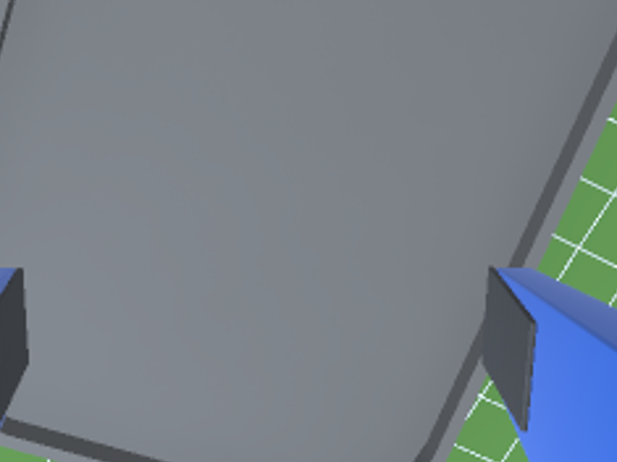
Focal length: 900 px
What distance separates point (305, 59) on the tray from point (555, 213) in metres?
0.078 m
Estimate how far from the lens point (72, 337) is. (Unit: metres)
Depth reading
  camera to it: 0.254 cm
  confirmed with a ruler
Roughly 0.254 m. The 0.254 cm figure must have the wrong number or unit.
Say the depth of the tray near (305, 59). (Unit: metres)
0.232 m
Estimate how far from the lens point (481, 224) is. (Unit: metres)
0.254 m
